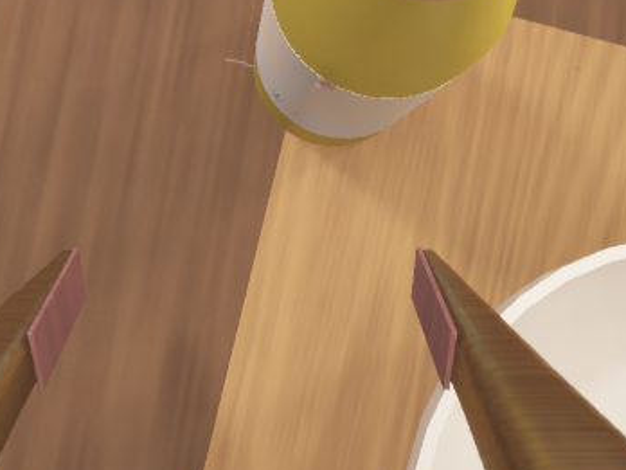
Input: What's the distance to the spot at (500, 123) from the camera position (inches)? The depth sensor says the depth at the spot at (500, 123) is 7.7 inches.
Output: 7.7 inches
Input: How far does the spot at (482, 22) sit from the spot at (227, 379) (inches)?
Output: 4.7 inches
